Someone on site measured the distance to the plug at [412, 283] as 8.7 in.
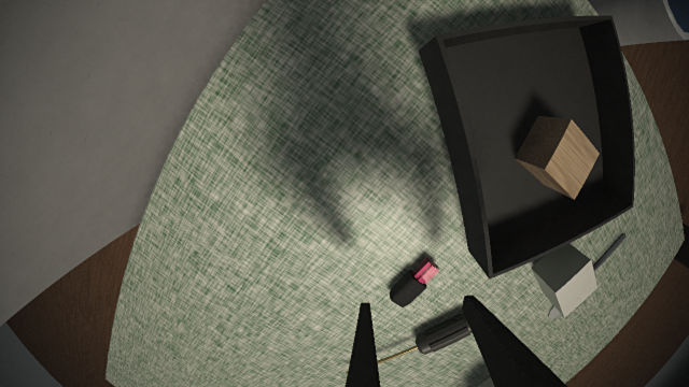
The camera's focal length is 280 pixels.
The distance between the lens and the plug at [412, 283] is 8.7 in.
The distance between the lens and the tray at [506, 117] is 7.6 in.
